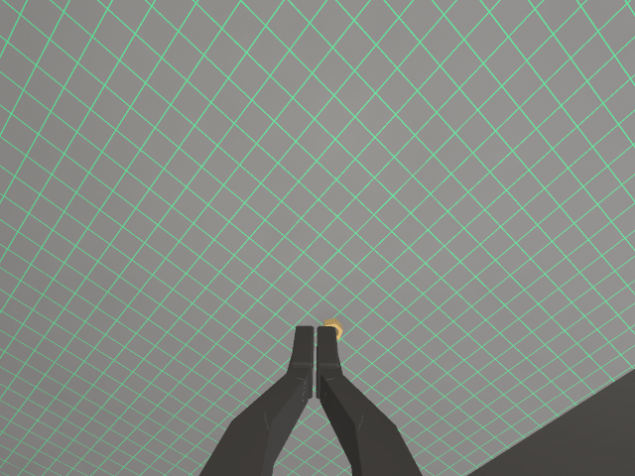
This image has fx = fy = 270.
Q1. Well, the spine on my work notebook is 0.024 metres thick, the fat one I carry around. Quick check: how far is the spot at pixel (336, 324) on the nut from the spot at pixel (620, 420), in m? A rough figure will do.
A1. 1.61 metres

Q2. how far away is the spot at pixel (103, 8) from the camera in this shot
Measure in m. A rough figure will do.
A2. 0.14 metres

